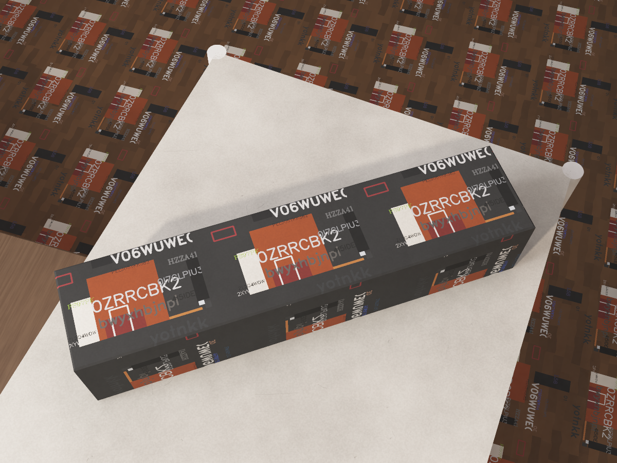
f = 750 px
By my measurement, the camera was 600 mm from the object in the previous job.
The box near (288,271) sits 303 mm from the camera.
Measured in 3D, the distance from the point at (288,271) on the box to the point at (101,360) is 80 mm.
